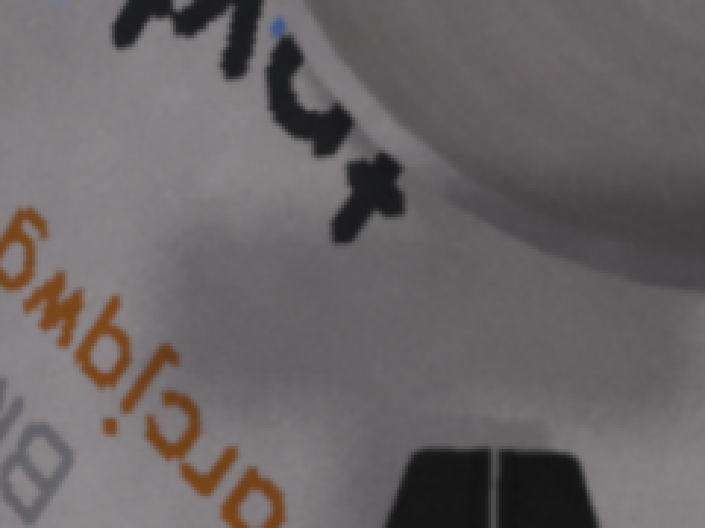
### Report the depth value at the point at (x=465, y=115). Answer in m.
I'd say 0.12 meters.

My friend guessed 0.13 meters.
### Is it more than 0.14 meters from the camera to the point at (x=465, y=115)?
Nope

